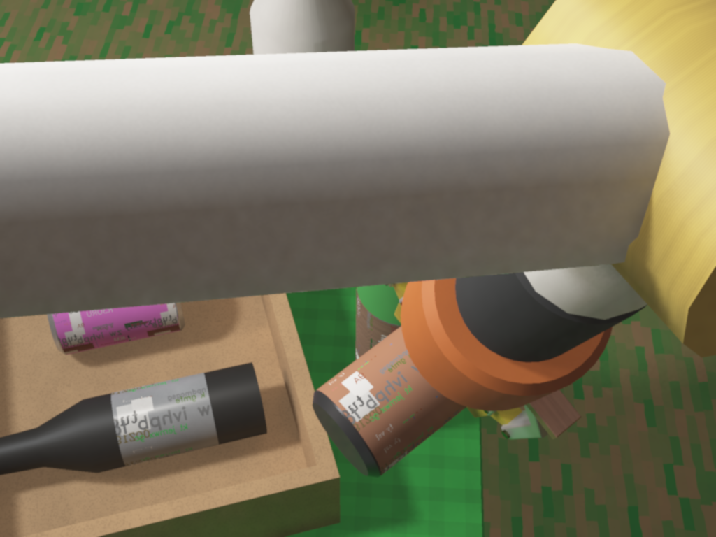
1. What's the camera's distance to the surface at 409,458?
Close to 807 millimeters.
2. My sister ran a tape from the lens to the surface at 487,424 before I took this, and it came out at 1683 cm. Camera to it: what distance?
That 1683 cm doesn't fit this picture. I'd estimate 1683 millimeters.
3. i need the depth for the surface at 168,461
800 millimeters from the camera.
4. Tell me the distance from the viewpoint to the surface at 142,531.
Roughly 693 millimeters.
